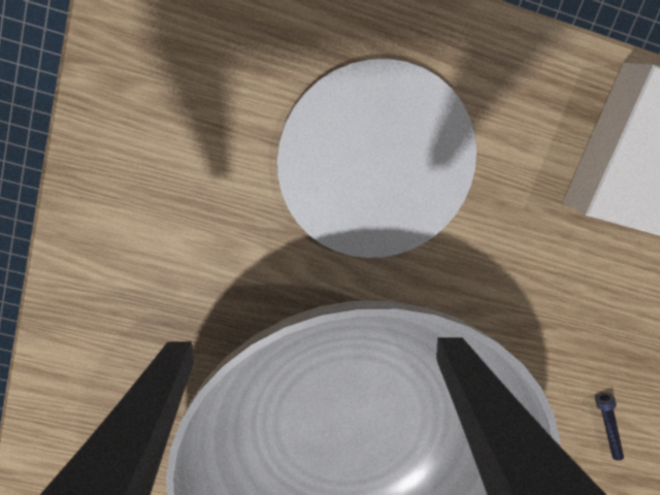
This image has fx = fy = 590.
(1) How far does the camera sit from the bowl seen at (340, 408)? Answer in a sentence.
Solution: It's about 11.6 inches away.
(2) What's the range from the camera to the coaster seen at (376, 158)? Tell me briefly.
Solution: Estimated at 10 inches.
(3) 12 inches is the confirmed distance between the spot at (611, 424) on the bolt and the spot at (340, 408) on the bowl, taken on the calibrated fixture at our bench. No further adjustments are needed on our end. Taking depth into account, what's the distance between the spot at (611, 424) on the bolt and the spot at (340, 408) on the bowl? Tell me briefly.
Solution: Straight line: 12 inches.
